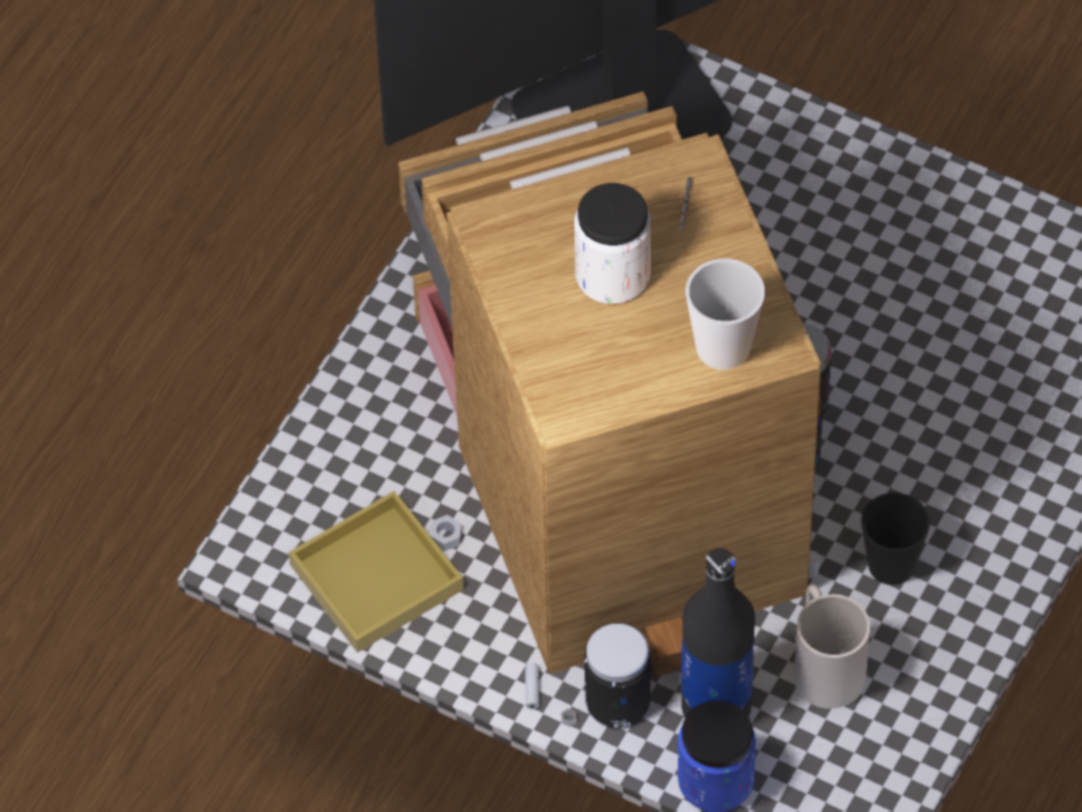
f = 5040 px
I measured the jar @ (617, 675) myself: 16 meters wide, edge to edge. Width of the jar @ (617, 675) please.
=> I think there's been a mix-up: it looks like 0.07 meters, not 16 meters.
